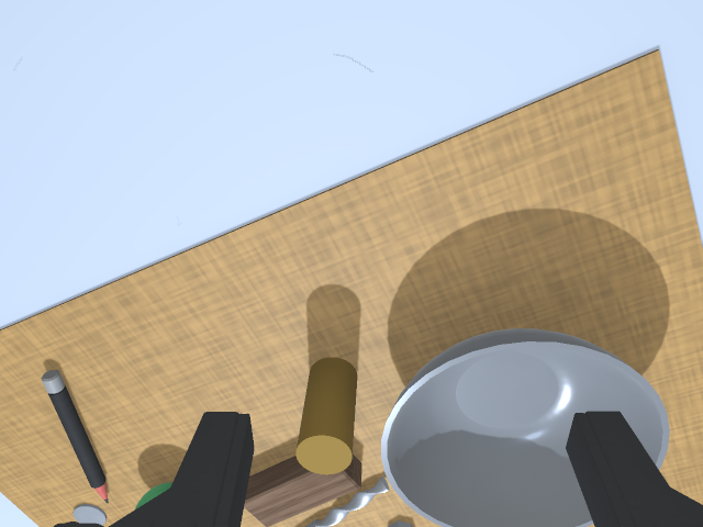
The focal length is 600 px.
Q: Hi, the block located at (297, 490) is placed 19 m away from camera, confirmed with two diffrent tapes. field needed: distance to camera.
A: I think there's been a mix-up: it looks like 0.35 m, not 19 m.
